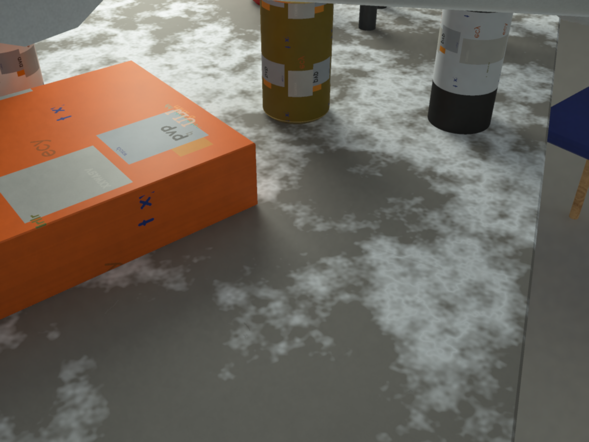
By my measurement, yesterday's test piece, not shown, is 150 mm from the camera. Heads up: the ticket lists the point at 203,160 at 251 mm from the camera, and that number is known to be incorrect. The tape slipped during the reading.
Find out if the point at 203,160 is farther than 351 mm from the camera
Yes
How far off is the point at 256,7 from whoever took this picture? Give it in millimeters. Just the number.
893
